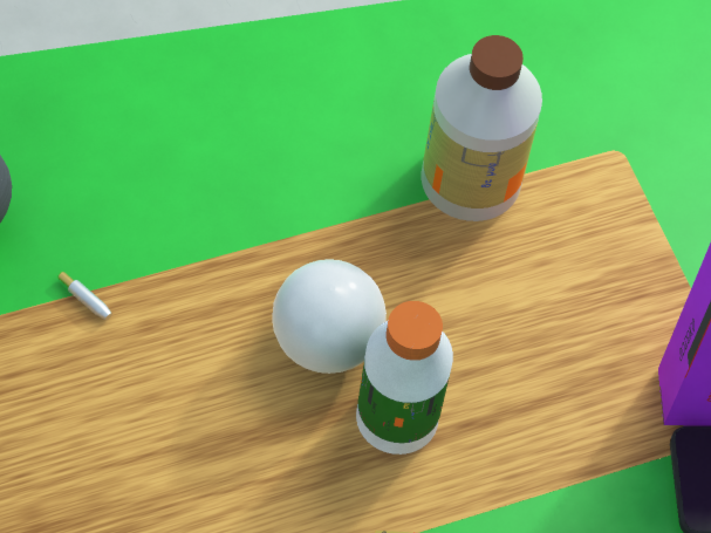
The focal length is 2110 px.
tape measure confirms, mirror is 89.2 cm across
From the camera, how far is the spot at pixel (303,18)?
138.4 cm
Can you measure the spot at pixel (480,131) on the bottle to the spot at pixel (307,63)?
17.6 cm
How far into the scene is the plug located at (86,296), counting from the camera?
125.7 cm
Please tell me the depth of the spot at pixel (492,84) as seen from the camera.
121.6 cm
